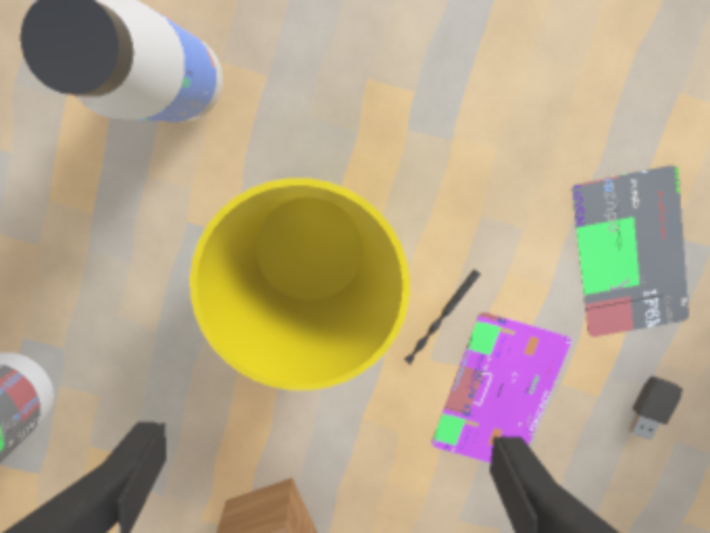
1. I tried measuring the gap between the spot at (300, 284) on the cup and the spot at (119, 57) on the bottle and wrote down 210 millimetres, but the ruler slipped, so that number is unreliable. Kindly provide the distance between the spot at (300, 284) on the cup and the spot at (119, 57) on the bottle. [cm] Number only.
16.4
